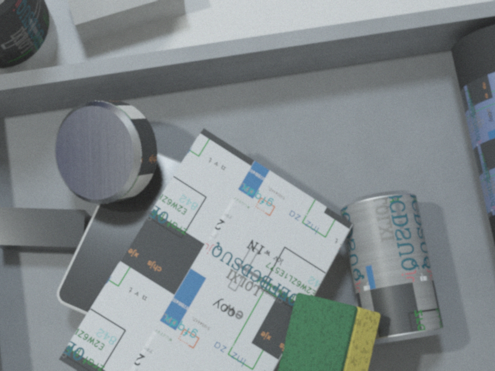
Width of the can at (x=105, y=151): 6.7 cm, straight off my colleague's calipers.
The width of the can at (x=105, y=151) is 6.7 cm.
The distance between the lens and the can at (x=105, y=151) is 54 cm.
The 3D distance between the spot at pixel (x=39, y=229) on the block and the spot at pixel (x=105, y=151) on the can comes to 7.7 cm.
